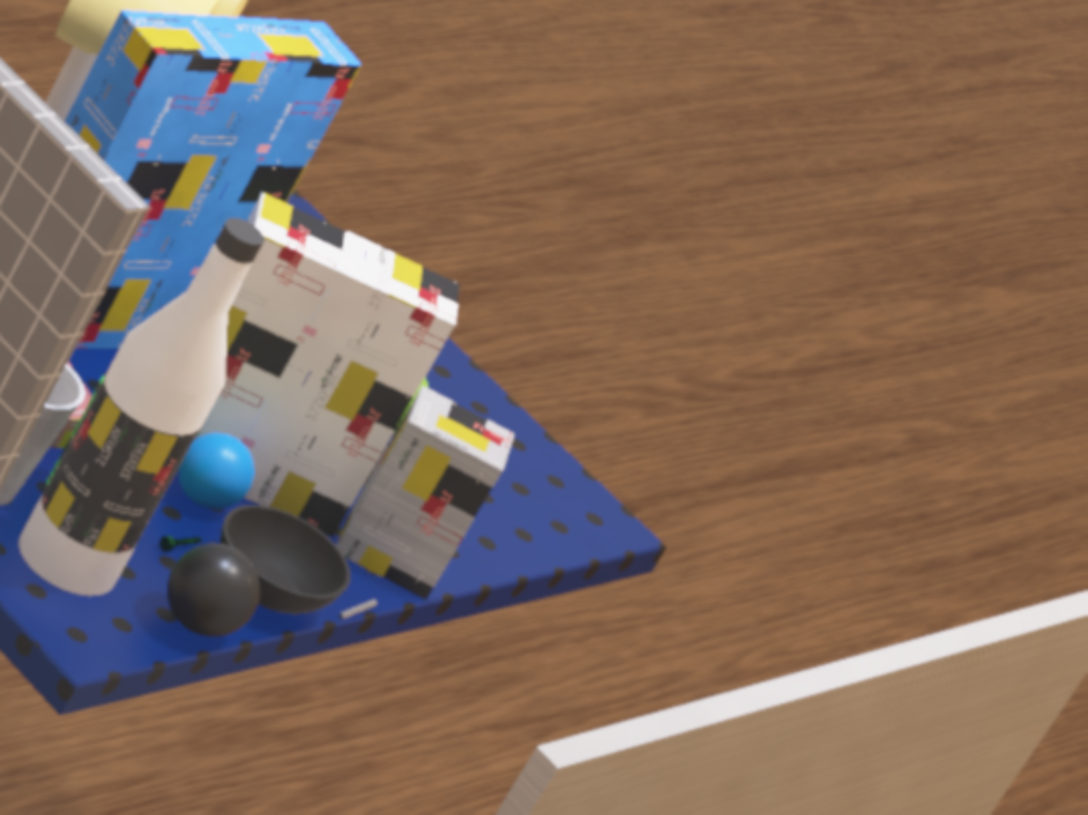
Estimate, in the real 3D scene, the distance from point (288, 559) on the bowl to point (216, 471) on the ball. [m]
about 0.08 m

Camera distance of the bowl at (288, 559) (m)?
about 3.4 m

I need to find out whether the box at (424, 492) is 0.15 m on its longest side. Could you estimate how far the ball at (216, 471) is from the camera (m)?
about 3.4 m

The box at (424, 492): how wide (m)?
about 0.08 m

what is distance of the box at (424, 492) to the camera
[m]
about 3.43 m

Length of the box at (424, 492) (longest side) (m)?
about 0.14 m

